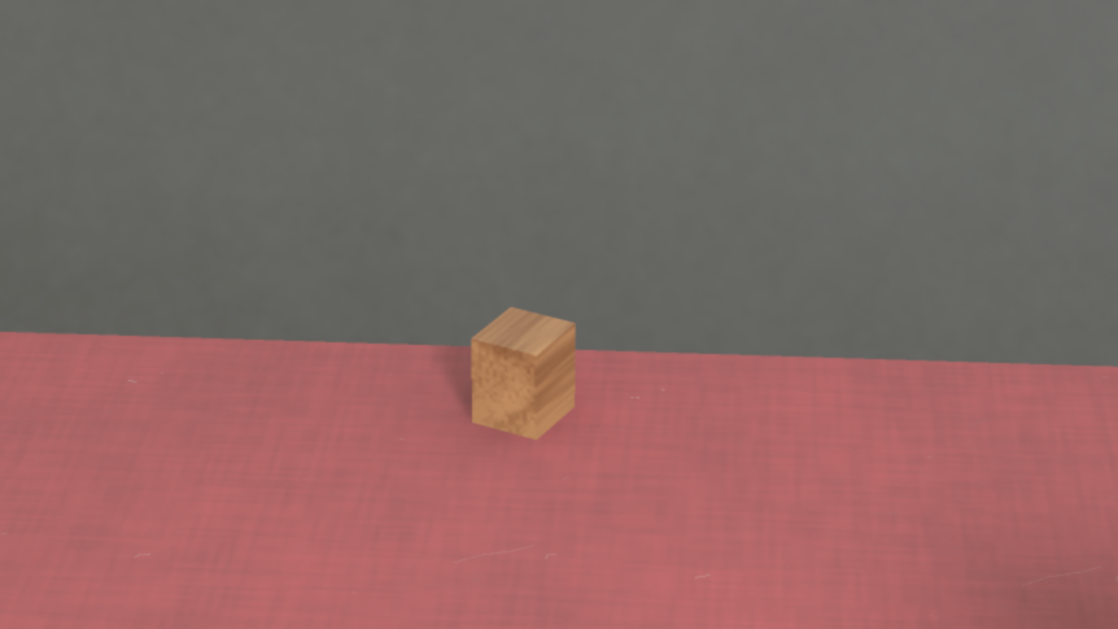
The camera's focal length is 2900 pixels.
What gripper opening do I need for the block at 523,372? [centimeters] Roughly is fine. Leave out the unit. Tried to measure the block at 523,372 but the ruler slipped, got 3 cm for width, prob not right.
4
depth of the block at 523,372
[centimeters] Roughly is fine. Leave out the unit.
103
